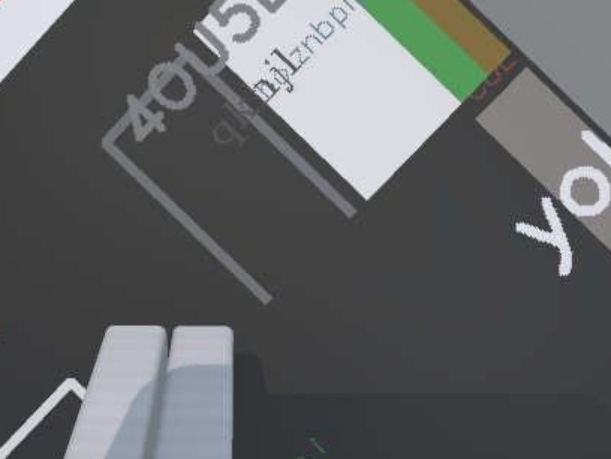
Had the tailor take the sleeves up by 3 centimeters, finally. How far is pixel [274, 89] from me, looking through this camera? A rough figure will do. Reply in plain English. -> Pixel [274, 89] sits about 11 centimeters away.
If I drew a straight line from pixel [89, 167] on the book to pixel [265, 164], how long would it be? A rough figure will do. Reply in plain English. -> 3 centimeters
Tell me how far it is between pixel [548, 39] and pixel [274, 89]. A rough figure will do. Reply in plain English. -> My estimate is 6 centimeters.
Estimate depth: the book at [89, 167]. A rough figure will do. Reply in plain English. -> That's 11 centimeters.
